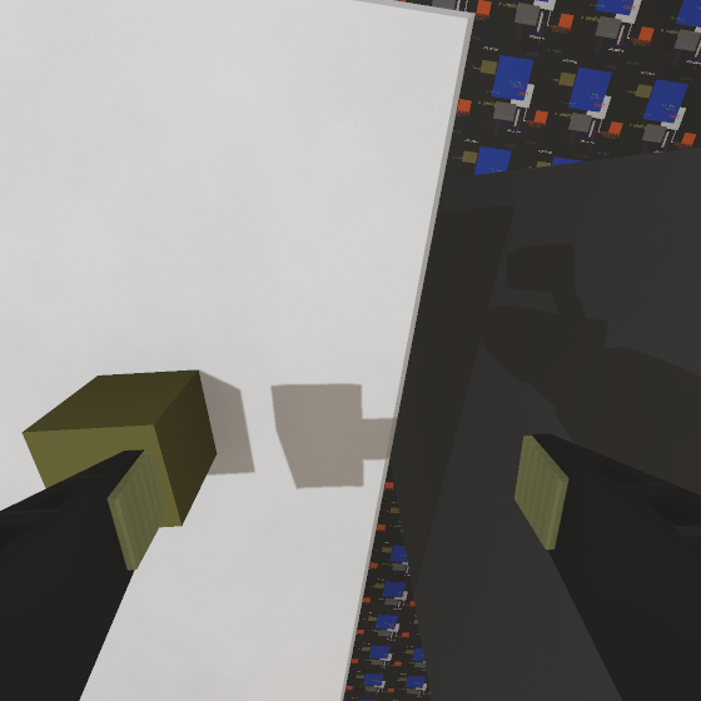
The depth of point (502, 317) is 54.1 cm.
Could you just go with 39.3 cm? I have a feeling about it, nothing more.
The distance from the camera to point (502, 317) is 54.1 cm.
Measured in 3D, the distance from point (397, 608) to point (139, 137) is 177.4 cm.
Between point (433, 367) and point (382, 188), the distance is 76.6 cm.
